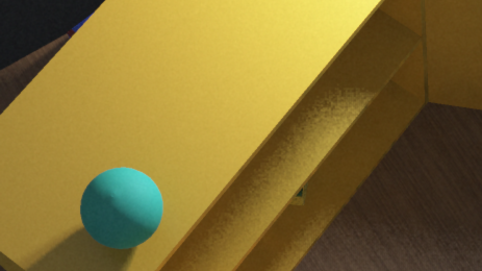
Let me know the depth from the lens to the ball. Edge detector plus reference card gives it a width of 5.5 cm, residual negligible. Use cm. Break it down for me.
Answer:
Physical size = 5.5 cm (from the question)
Edge pixels: (80, 208), (162, 208)
Size in the image = 162 - 80 = 82 px
Focal length ≈ 1440 px
Distance = focal length · physical size / size in the image = 1440 · 5.5 / 82 = 96.6 cm
